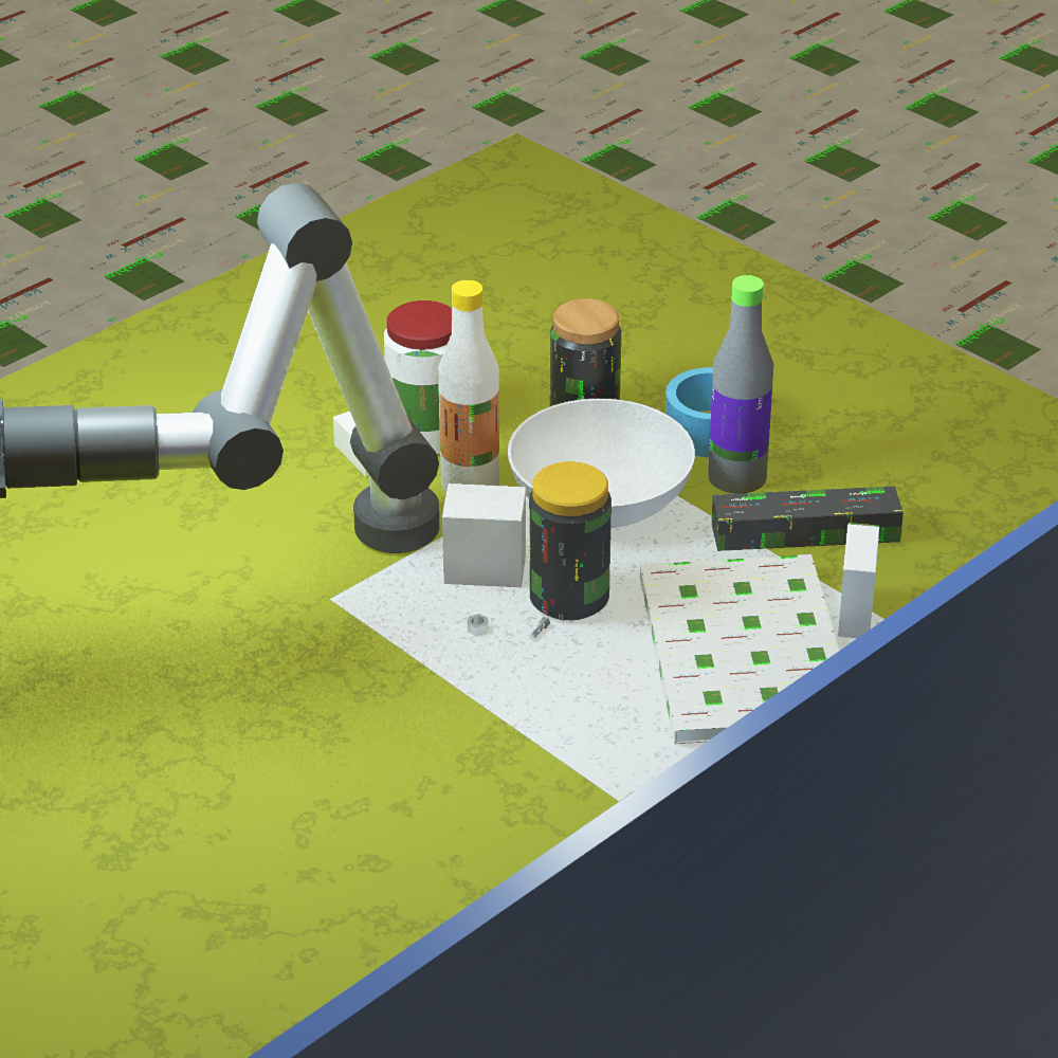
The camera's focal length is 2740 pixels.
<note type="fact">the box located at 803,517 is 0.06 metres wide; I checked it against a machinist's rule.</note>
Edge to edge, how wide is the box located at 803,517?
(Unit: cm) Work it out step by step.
Physical size = 6.0 cm (your figure)
Answer: 6.0 cm
